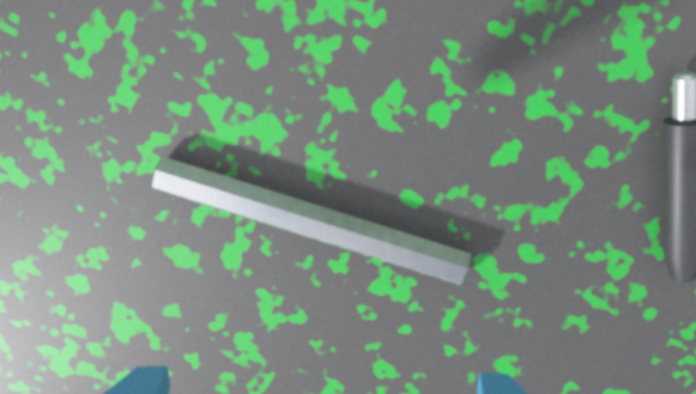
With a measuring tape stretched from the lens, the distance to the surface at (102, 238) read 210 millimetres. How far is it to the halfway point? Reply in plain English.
That comes to 105 millimetres.
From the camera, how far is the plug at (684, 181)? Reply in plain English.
The plug at (684, 181) has a depth from the camera of 174 millimetres.
